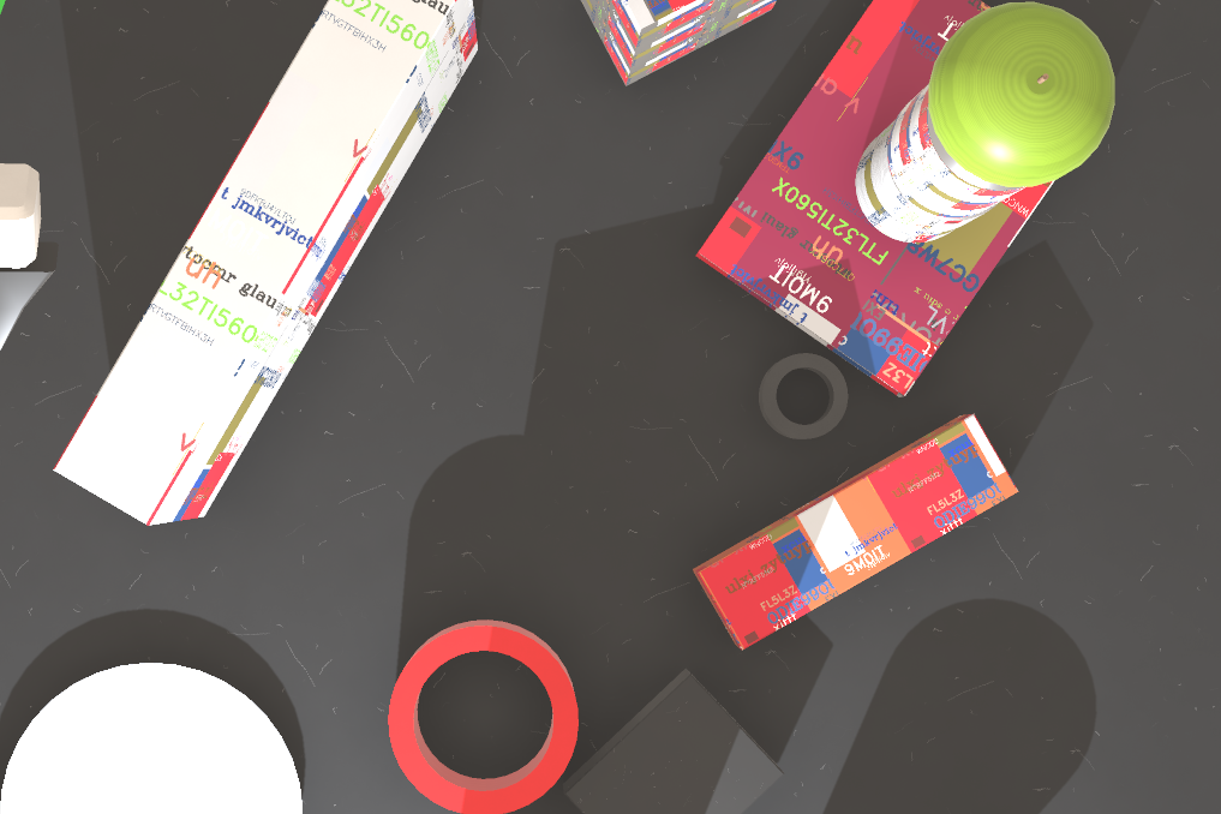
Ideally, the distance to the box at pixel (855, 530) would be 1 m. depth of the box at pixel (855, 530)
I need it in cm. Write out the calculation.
True size ≈ 17.5 cm
Edge pixels: (715, 610), (994, 450)
Size in pixels = √((994 - 715)² + (610 - 450)²) = 322 px
Focal length ≈ 2280 px
Distance from the camera = focal length · true size / size in pixels = 2280 · 17.5 / 322 = 123.9 cm
